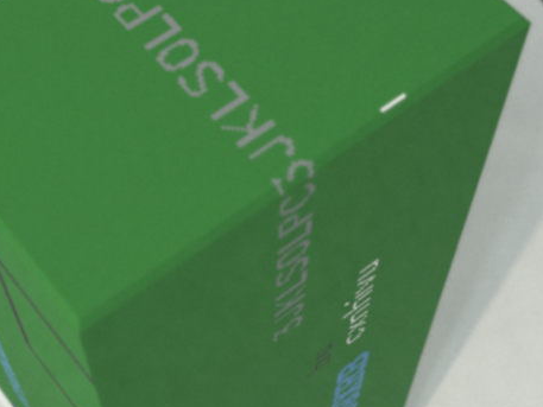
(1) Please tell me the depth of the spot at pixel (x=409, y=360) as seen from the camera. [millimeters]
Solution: It's about 195 mm away.
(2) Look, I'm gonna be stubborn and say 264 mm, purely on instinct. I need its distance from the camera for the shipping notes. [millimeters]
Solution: 195 mm from the camera.
